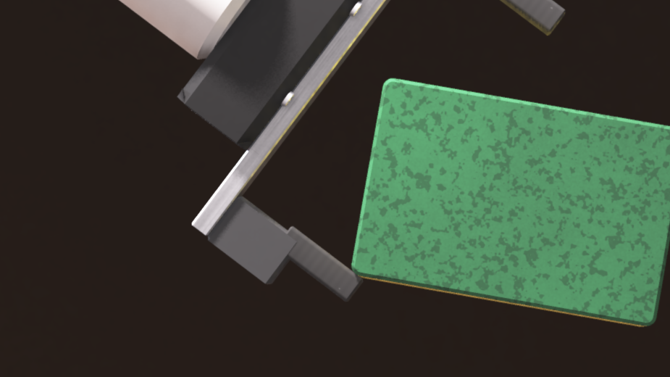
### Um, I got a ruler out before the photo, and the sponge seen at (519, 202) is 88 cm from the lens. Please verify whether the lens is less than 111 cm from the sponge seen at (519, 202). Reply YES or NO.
YES

